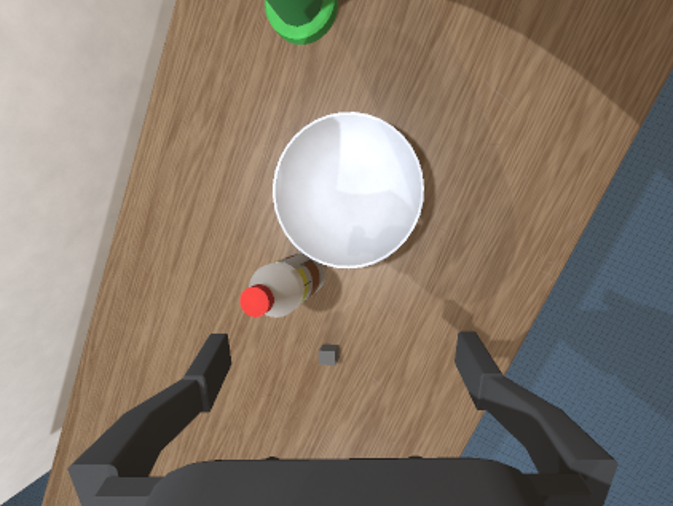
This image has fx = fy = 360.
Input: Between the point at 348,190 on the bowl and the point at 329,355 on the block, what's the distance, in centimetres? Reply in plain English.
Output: Approximately 21.9 cm.
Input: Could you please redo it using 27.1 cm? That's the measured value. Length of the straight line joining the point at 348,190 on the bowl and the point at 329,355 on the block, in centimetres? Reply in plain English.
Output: It's 27.1 cm, as stated.
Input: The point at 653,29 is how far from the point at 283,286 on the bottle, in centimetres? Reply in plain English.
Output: Straight line: 58.9 cm.
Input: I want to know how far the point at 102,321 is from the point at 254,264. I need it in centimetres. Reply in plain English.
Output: I get 35.5 cm.
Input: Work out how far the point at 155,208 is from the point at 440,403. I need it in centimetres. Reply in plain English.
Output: Straight line: 60.9 cm.
